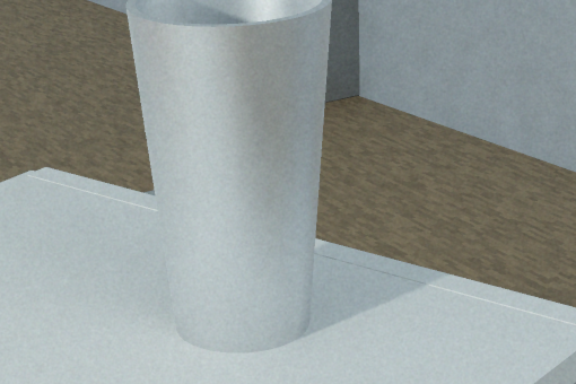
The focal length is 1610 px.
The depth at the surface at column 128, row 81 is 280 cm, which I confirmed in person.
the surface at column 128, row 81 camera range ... 280 cm
